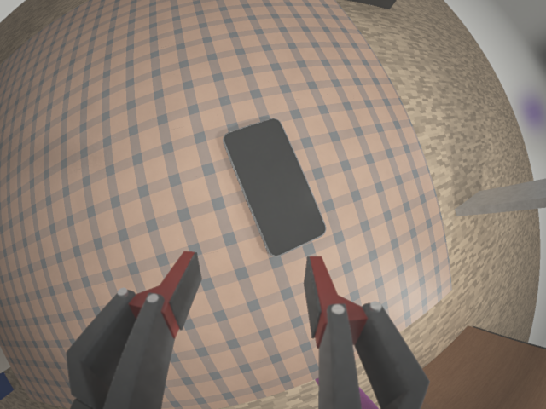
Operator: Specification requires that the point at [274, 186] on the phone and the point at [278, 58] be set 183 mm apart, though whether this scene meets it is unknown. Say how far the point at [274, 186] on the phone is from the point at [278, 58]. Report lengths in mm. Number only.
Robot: 202
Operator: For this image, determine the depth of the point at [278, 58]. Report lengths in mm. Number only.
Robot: 283
